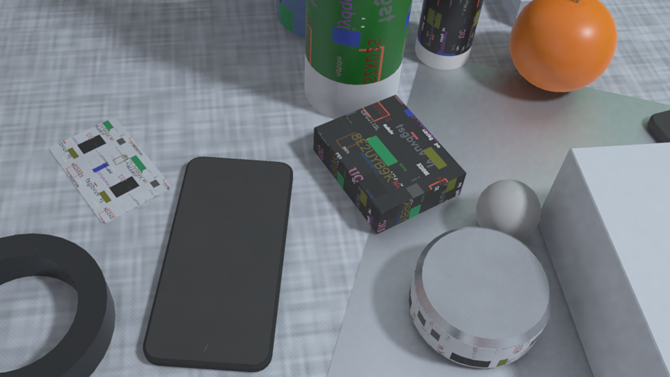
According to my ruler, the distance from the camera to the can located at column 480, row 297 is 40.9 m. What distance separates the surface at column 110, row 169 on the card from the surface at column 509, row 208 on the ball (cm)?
around 28.2 centimeters
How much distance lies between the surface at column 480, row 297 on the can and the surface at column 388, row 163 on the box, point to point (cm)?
around 12 centimeters
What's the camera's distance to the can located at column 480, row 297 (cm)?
That 40.9 m doesn't fit this picture. I'd estimate 40.9 centimeters.
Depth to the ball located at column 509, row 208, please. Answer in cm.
around 44.6 centimeters
